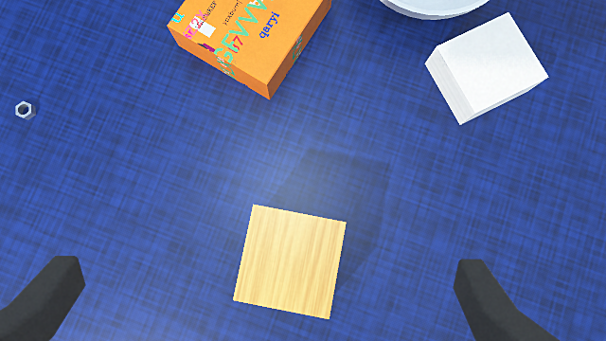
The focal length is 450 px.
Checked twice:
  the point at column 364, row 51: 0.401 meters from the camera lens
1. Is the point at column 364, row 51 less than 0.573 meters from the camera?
yes
